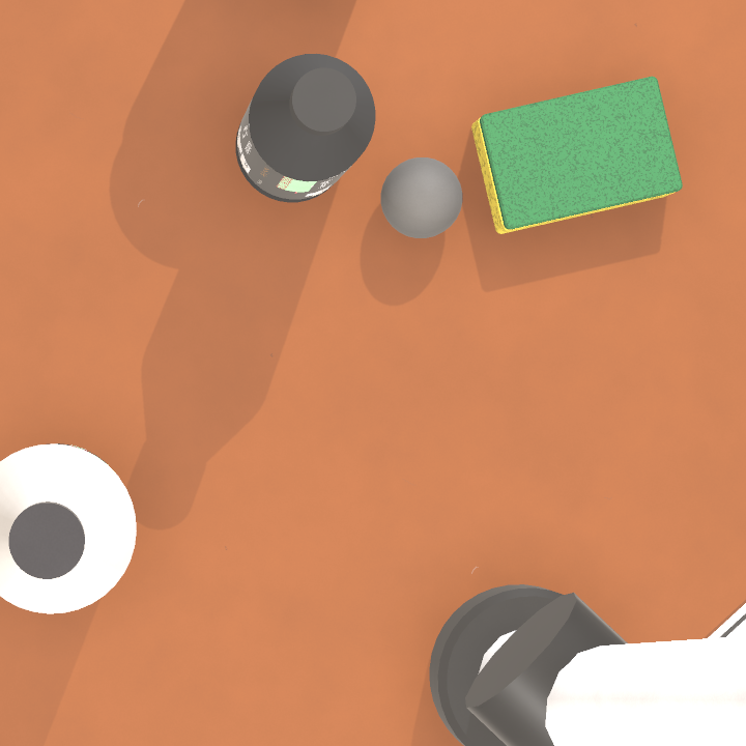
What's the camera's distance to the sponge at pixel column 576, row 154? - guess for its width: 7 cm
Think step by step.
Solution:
True size: about 6.2 cm
Edge pixels: (563, 97), (589, 212)
Apparent size = sqrt((589 - 563)^2 + (212 - 97)^2) = 118 px
Focal length: about 2080 px
Depth = focal length * true size / apparent size = 2080 * 6.2 / 118 = 109.3 cm
